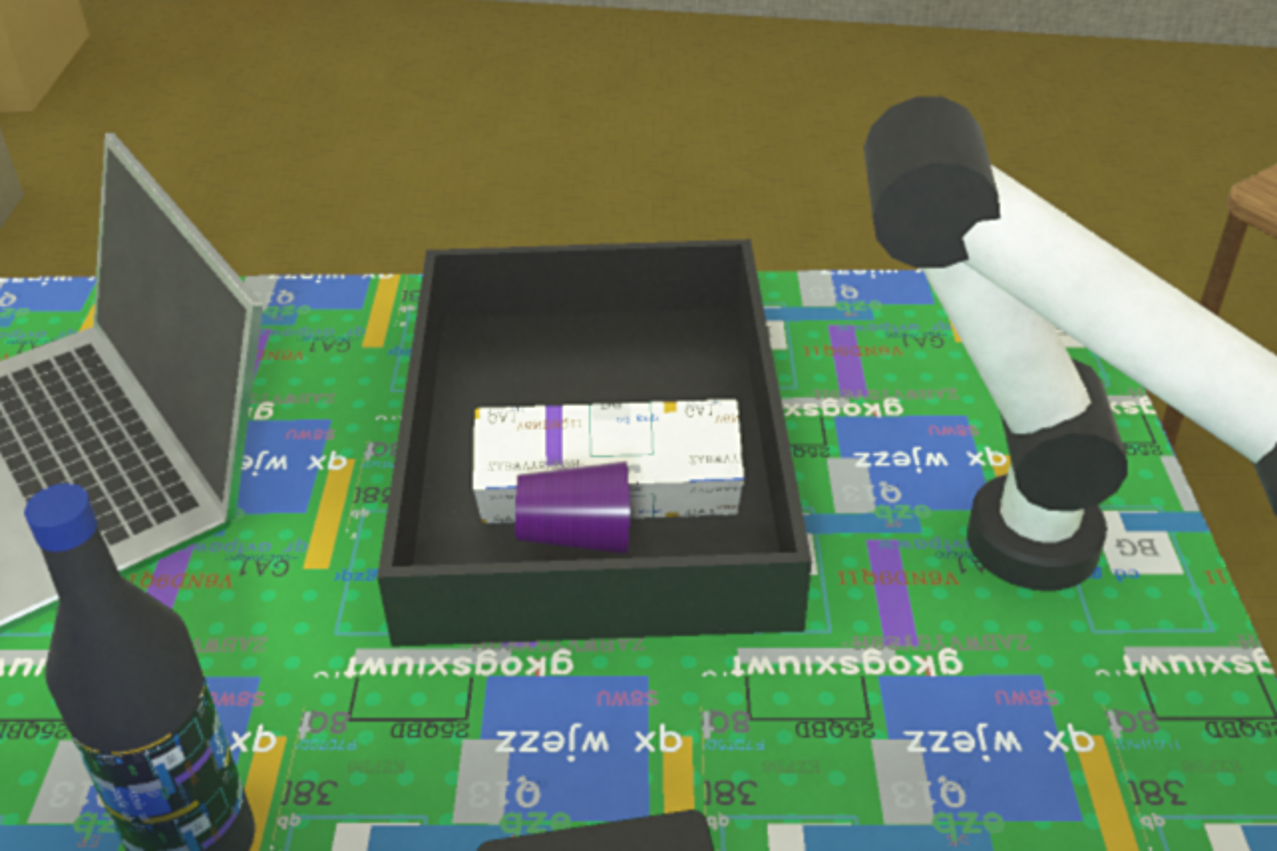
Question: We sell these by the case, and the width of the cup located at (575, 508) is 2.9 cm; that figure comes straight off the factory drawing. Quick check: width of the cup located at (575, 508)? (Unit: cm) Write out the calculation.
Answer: Physical span ≈ 2.9 cm (given)
There's nothing to calculate: the width is 2.9 cm.
